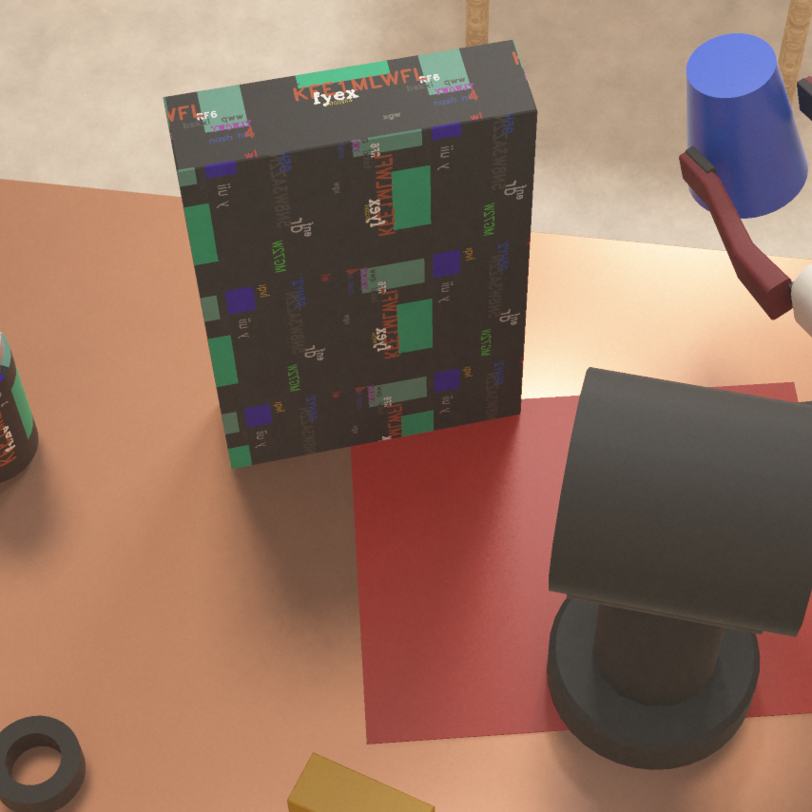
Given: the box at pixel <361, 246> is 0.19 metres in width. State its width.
0.19 metres
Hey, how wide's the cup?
0.064 metres
